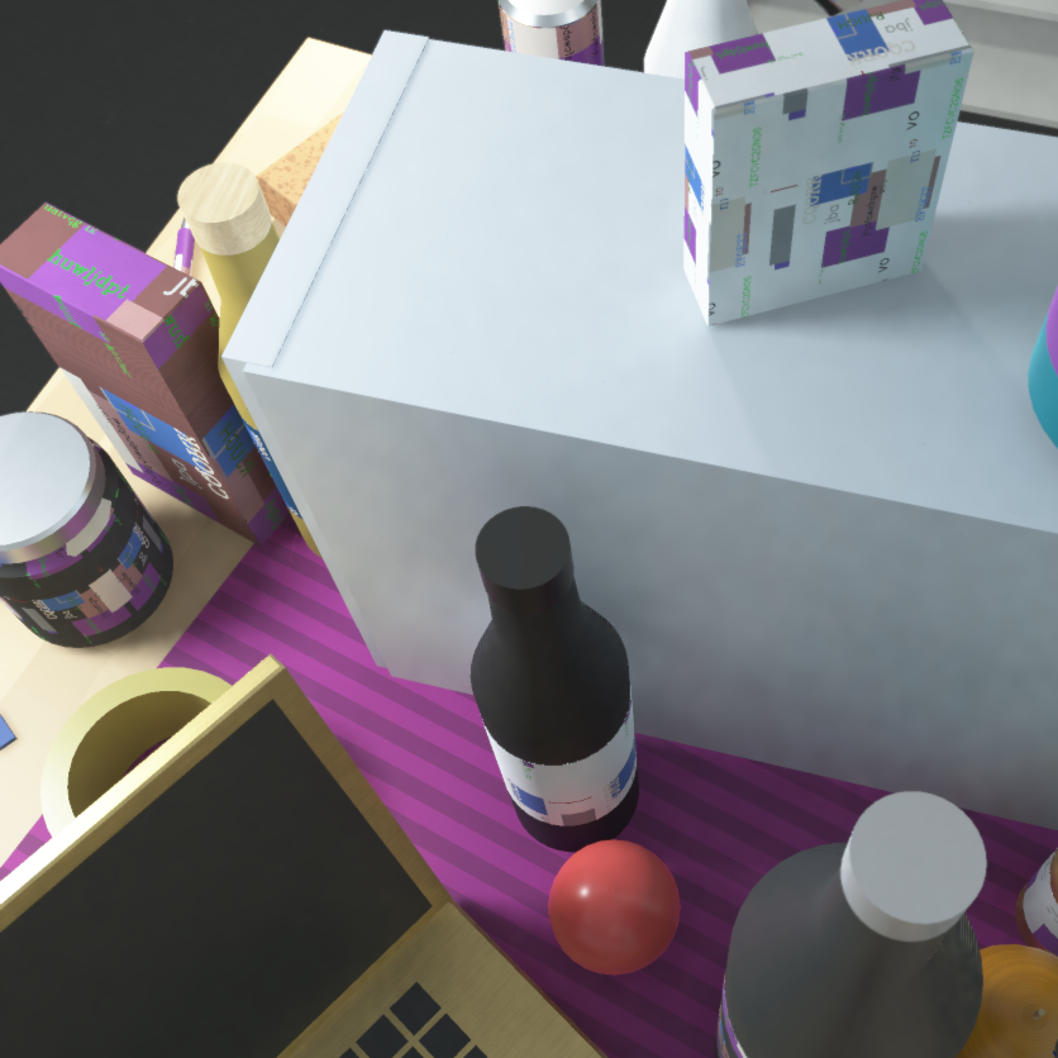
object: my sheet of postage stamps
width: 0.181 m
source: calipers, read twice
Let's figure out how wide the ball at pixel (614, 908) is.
~0.055 m.

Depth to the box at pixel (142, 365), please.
~0.55 m.

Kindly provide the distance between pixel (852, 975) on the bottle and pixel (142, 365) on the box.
~0.396 m.

